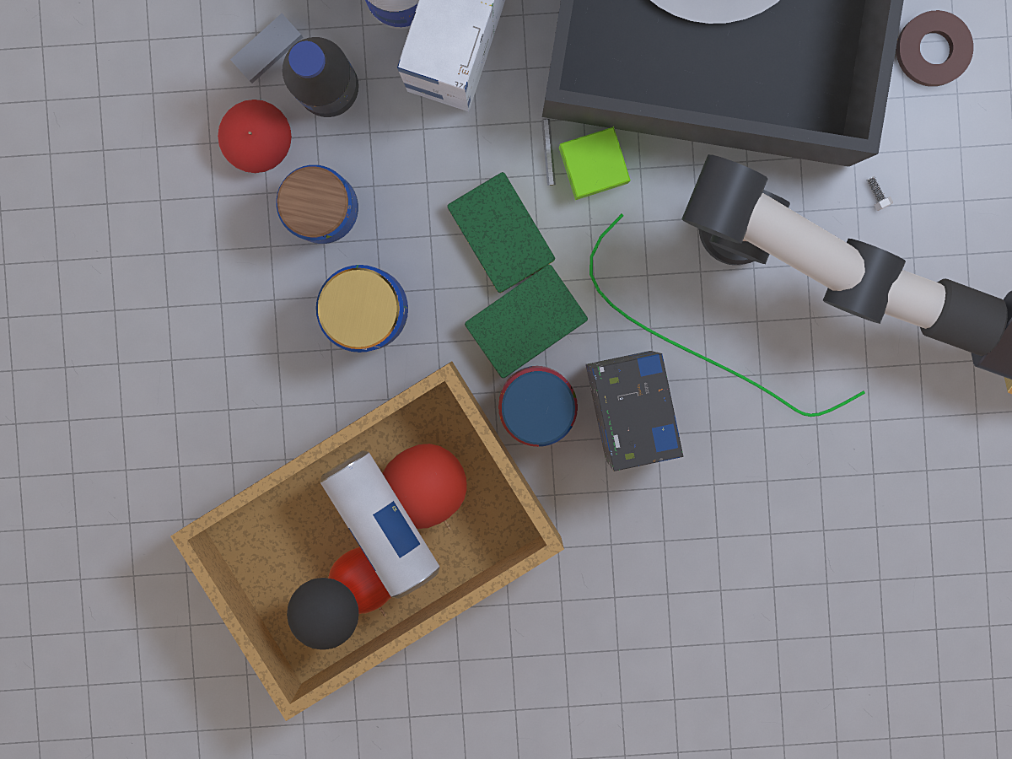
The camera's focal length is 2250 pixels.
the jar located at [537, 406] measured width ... 7 centimeters
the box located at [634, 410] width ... 7 centimeters
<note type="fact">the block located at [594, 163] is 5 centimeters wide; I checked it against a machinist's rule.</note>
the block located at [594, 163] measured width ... 5 centimeters
